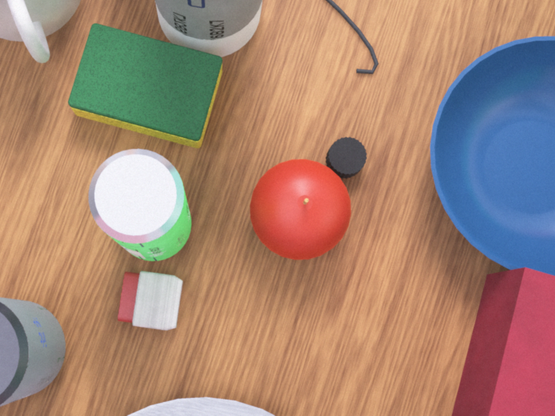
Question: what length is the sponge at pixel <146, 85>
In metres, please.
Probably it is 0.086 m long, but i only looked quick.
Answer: 0.096 m

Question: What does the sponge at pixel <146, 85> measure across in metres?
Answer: 0.065 m

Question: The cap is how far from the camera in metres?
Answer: 0.577 m

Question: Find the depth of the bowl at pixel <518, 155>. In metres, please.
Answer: 0.59 m

